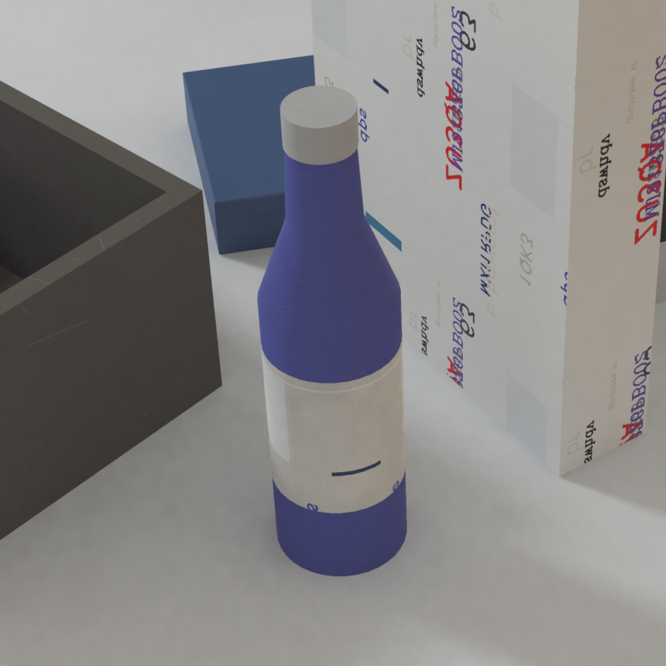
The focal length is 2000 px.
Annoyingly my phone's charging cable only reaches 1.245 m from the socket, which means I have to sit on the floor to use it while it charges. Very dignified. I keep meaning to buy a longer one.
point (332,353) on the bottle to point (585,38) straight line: 0.162 m
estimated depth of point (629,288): 0.895 m
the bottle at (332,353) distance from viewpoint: 0.816 m
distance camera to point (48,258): 1.041 m
